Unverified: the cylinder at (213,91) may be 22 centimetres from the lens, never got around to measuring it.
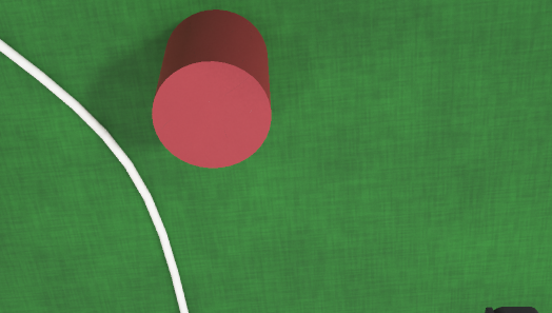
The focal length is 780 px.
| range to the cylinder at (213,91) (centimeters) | 30.1 |
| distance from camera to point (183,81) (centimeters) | 29.9 |
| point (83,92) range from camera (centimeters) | 36.3 |
